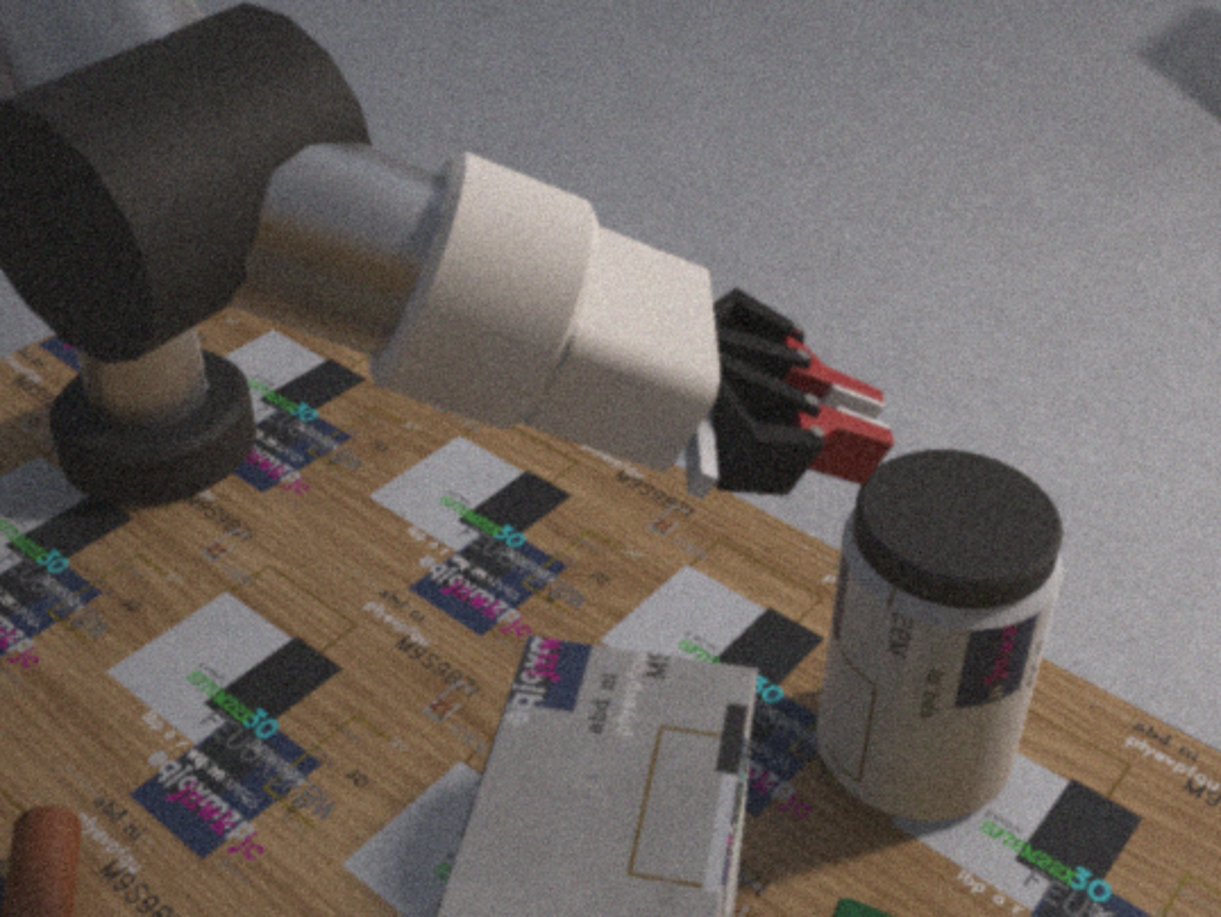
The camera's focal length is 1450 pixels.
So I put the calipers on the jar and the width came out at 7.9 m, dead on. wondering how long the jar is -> 14.9 cm.
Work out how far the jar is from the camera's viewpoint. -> 52.3 cm.
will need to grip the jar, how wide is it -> Roughly 7.9 cm. The 7.9 m figure must have the wrong number or unit.
